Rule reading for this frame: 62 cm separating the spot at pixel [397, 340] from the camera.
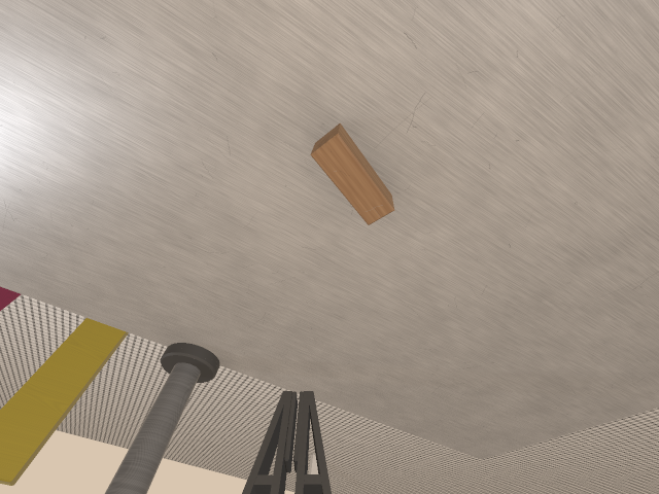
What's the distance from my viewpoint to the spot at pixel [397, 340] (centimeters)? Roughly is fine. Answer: No need to estimate: it's 62 cm.
